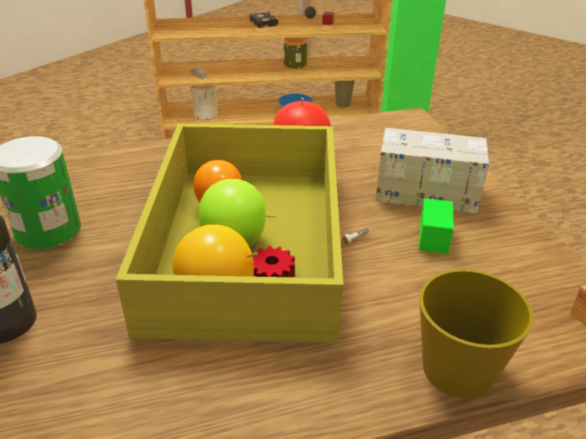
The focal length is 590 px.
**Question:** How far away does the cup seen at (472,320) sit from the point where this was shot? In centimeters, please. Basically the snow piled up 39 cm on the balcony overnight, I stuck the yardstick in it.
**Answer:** 53.9

